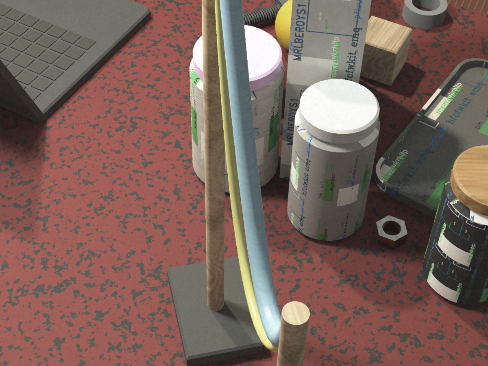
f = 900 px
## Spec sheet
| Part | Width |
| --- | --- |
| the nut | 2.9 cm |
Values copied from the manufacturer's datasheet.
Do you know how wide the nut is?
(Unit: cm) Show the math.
Real size = 2.9 cm (given)
There's nothing to calculate: the width is 2.9 cm.
